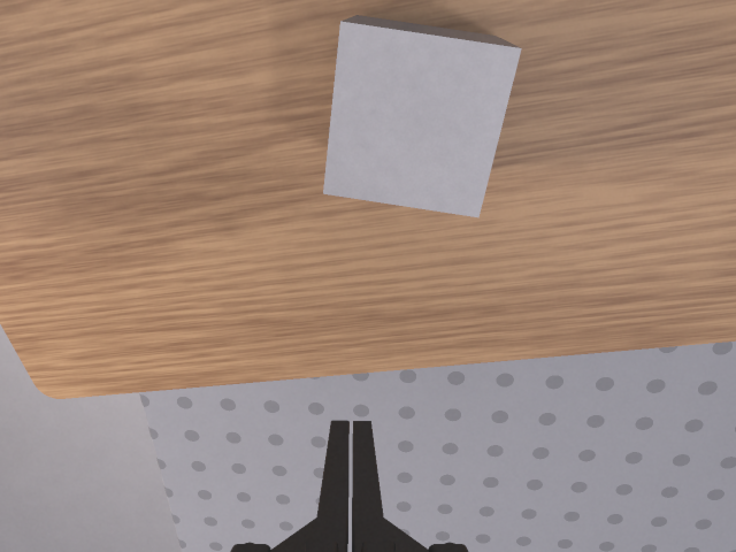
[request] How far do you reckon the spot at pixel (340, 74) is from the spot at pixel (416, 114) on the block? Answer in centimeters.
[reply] around 2.6 cm
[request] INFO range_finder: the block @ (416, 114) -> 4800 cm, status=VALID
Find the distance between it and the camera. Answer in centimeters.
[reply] Roughly 16.7 cm. The 4800 cm figure must have the wrong number or unit.
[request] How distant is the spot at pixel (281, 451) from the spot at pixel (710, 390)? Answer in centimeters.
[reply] around 23.3 cm
